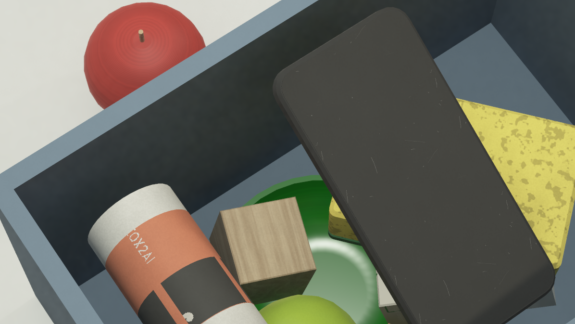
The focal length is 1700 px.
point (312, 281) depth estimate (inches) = 35
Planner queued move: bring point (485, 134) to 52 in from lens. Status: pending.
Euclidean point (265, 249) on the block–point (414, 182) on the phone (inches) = 4
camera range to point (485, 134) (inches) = 31
